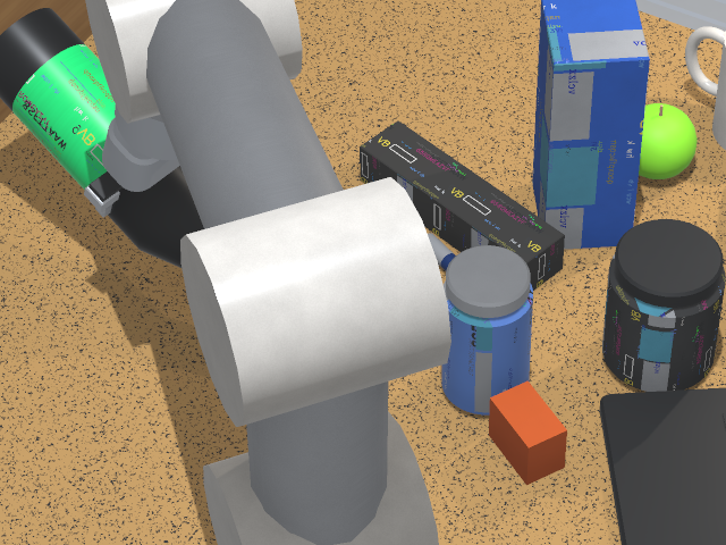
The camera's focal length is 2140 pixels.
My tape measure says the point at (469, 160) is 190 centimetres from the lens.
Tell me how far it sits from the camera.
190 centimetres

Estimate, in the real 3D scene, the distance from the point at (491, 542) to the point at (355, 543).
25.6 centimetres

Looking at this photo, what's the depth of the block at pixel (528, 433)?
162.8 centimetres

